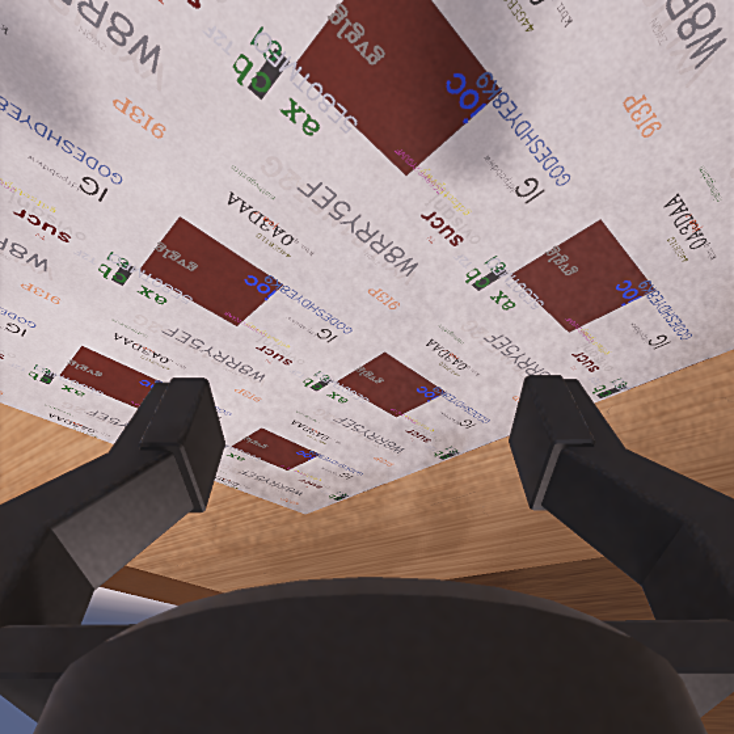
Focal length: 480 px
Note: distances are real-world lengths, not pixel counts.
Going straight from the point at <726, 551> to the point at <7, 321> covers 7 inches.
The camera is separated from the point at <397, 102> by 4 inches.
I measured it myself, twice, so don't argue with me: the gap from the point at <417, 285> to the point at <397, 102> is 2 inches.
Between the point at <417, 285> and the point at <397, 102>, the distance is 2 inches.
